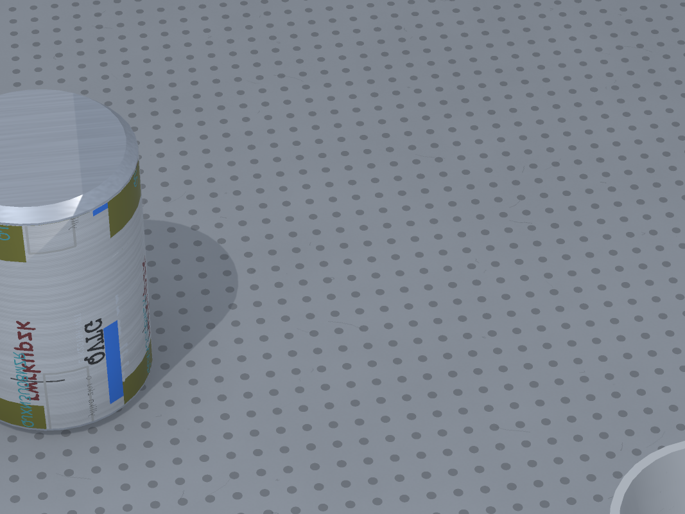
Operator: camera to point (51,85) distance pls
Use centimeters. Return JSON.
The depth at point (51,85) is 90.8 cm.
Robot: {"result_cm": 90.8}
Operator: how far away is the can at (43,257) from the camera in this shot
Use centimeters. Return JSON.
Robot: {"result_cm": 68.6}
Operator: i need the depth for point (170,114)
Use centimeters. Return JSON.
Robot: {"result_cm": 89.3}
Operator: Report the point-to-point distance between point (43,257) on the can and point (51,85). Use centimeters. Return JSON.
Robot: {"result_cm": 23.7}
